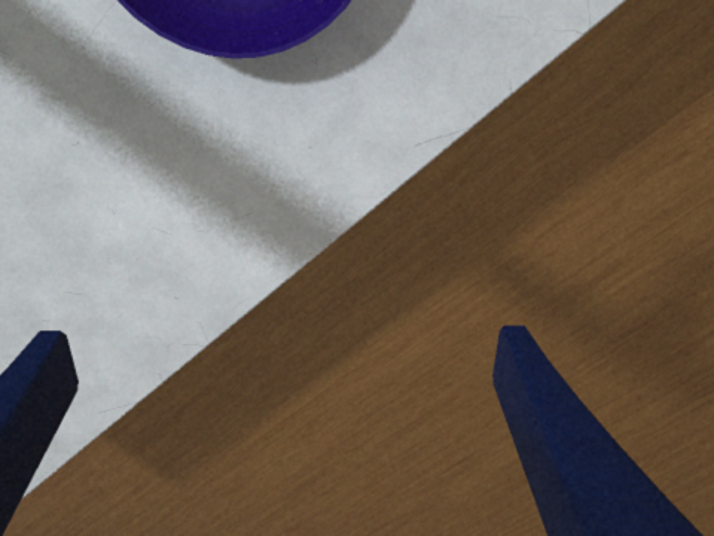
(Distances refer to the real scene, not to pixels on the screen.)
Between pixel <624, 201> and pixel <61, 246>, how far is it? 1.03 metres
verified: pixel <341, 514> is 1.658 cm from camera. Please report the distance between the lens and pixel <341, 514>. I think there's been a mix-up: it looks like 1.658 metres, not 1.658 cm.
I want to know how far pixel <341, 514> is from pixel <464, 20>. 1.471 metres
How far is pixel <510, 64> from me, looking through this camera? 0.447 metres
